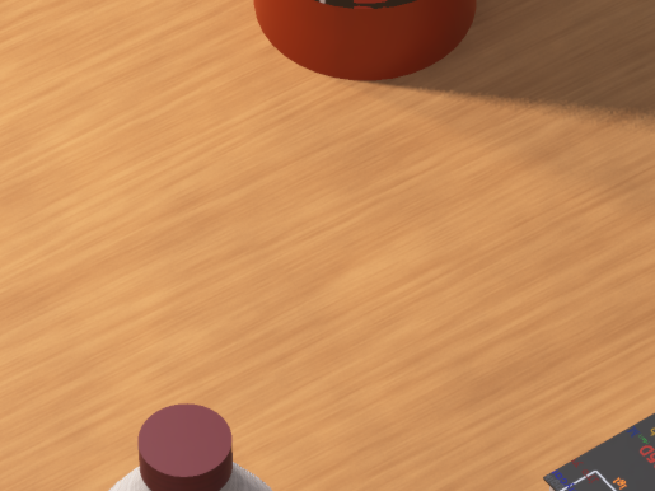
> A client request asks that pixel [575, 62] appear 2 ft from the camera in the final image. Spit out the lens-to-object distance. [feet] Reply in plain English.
5.9 ft from the camera.
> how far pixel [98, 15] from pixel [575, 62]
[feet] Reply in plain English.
I get 0.6 ft.
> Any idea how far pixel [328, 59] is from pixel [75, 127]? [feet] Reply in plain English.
That's roughly 0.3 ft.
